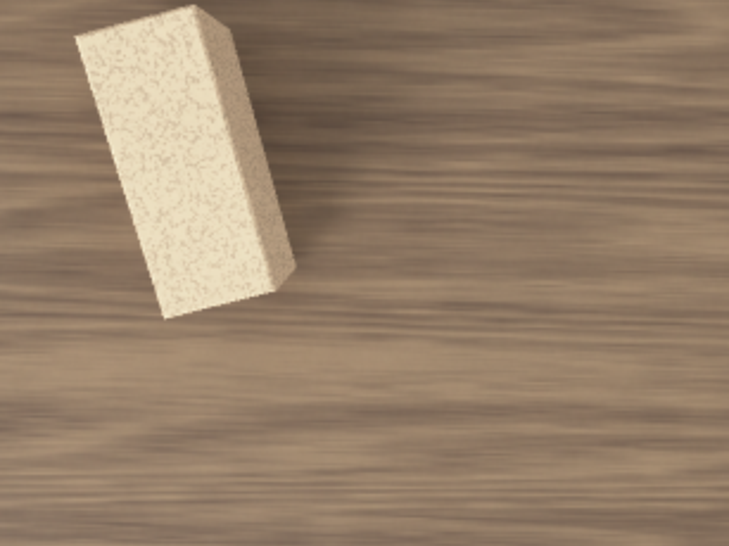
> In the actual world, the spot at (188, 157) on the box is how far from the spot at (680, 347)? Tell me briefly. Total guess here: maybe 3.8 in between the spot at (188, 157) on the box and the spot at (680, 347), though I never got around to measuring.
Somewhere around 6.5 in.
